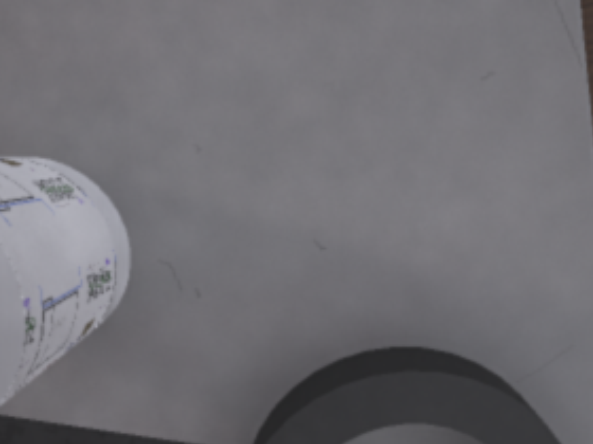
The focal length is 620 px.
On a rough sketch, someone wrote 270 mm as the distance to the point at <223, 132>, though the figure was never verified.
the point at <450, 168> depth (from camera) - 195 mm
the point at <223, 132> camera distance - 196 mm
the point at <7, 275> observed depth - 121 mm
